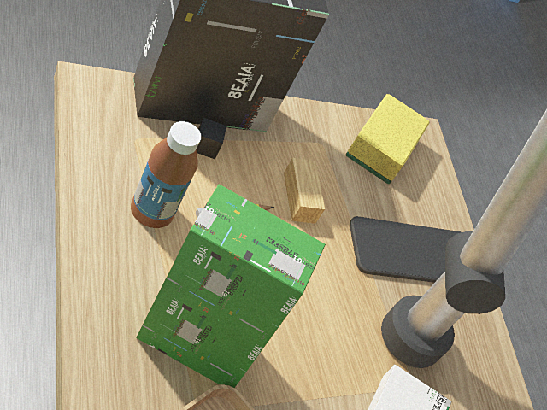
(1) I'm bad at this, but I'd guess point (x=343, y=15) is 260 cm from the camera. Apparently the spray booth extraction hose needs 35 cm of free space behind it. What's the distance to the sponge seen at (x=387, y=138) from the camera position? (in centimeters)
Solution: Around 109.7 cm.
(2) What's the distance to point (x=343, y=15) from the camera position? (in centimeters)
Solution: Around 258.7 cm.
